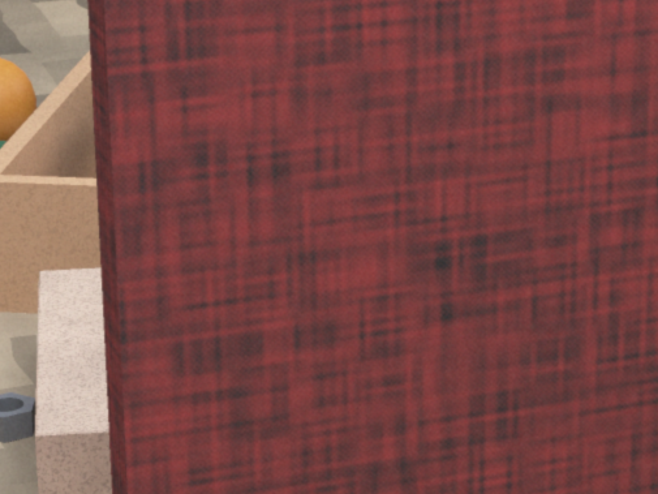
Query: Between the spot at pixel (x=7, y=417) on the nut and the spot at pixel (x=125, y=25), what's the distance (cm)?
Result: 50
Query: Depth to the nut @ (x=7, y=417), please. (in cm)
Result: 111
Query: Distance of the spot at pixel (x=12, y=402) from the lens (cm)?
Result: 113.1
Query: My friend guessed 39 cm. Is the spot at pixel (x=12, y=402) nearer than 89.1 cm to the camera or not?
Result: Nope
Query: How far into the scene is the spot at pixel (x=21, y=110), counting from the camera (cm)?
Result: 149.4
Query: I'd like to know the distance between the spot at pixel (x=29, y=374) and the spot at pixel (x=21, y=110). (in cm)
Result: 34.3
